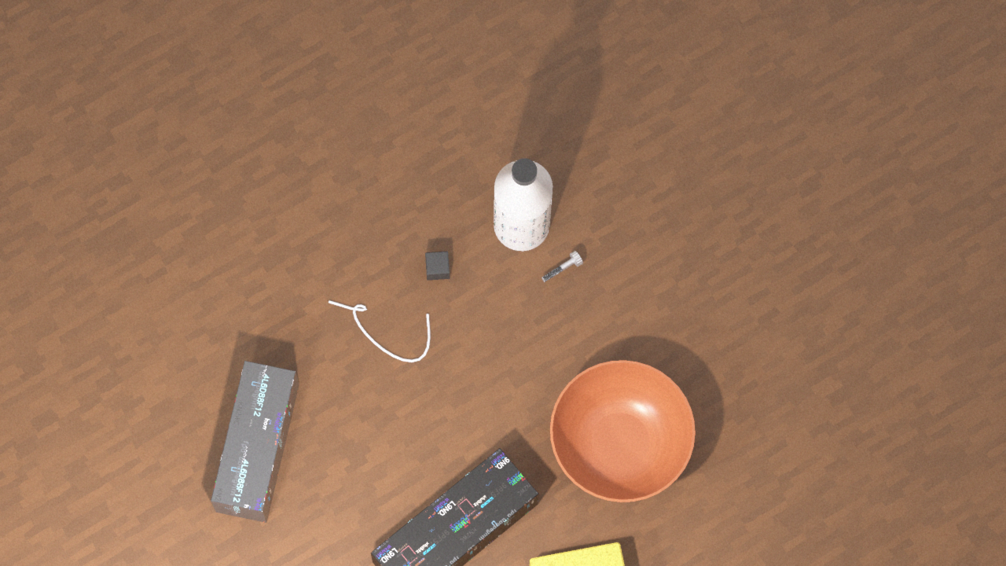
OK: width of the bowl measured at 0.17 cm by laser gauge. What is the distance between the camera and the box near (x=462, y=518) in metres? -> 3.36 m.
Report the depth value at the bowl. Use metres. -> 3.46 m.
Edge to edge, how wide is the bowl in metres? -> About 0.17 m, going by the photo. Is 0.17 cm a typo?
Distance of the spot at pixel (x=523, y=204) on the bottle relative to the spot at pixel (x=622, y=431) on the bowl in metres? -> 0.31 m.
